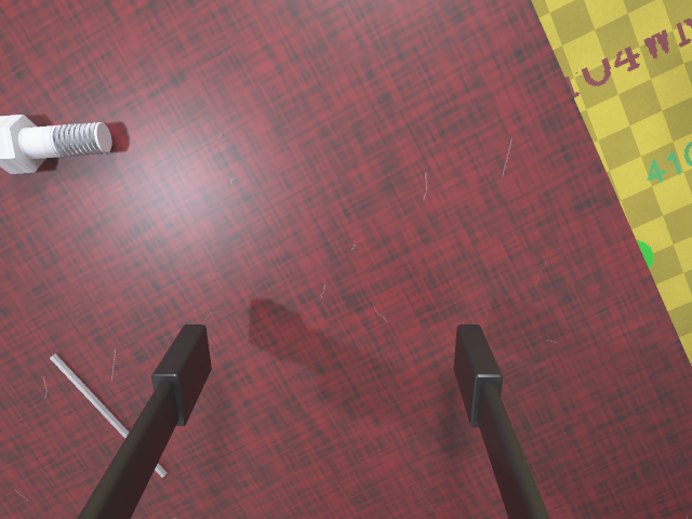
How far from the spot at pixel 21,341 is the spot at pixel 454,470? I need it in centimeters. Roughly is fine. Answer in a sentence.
I'd say 20 cm.
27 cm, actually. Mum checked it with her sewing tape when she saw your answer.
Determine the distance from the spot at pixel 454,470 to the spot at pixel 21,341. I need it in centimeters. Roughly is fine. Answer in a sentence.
The stated value is 27 cm.
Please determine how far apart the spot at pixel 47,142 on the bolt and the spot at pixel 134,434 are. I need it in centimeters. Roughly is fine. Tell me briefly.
Straight line: 16 cm.
